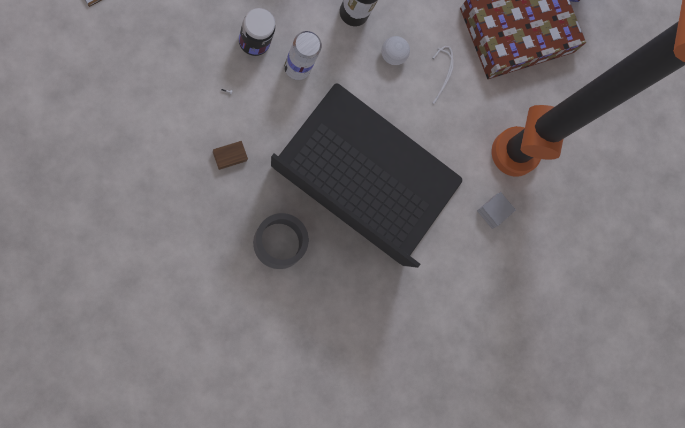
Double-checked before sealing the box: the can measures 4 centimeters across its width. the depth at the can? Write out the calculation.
Real size ≈ 4.0 cm (from the question)
Opposite edges: (290, 50), (315, 61)
Size in pixels = √((315 − 290)² + (61 − 50)²) = 27 px
Focal length ≈ 1000 px
Depth = focal length × real size / size in pixels = 1000 × 4.0 / 27 = 148.1 cm
